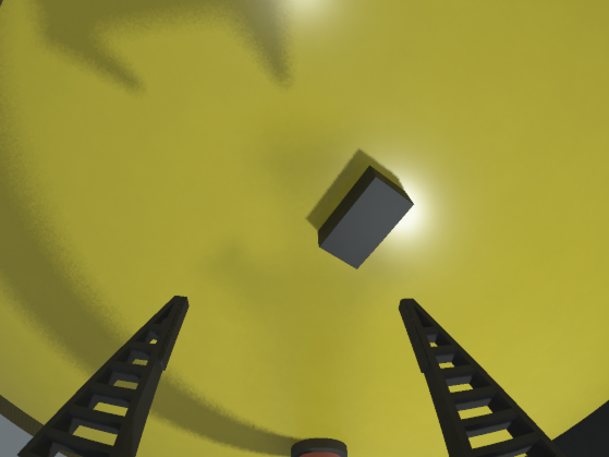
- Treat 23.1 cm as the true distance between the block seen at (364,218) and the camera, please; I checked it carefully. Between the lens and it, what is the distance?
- 23.1 cm
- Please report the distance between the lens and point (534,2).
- 17 cm
